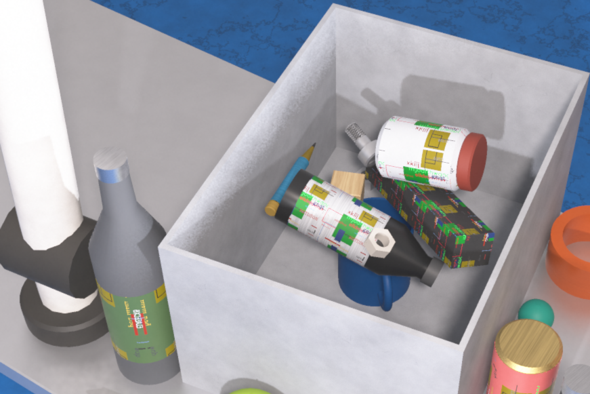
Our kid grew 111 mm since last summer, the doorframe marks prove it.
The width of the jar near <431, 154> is 65 mm.
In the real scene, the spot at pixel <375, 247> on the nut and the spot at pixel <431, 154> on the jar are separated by 120 mm, point to point.
